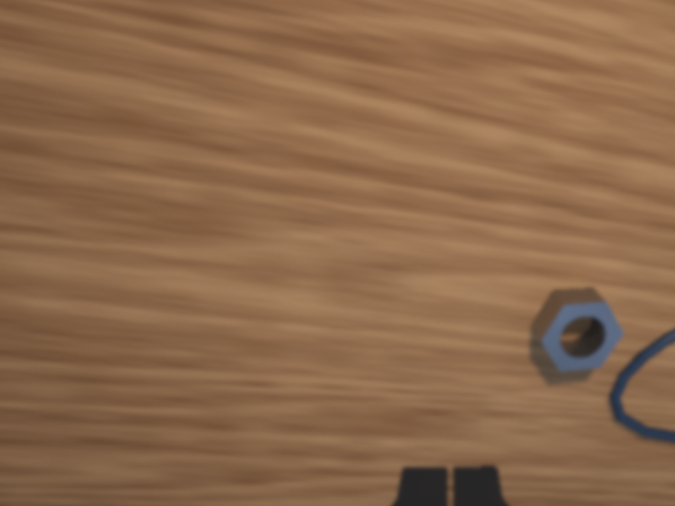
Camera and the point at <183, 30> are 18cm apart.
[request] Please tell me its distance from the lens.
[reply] 18cm
